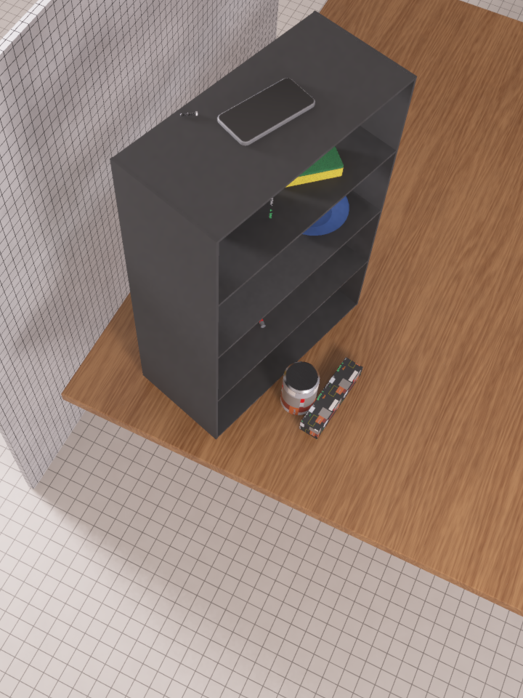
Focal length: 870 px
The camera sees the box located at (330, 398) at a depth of 183 cm.
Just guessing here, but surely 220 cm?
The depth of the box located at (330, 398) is 183 cm.
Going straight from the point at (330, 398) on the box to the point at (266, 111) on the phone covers 69 cm.
